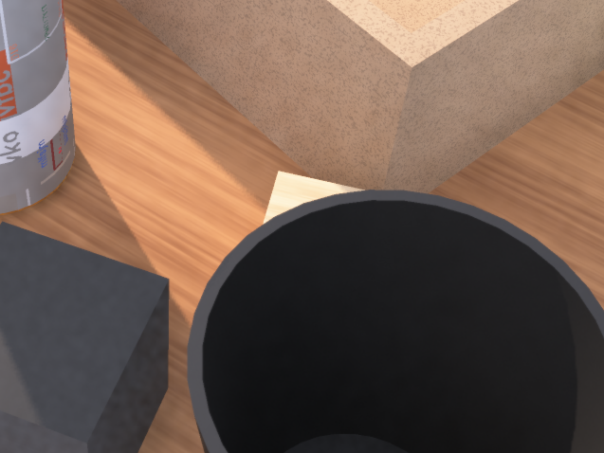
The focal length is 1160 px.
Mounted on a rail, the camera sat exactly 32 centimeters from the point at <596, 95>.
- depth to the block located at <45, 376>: 21 centimeters
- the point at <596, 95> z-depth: 32 centimeters
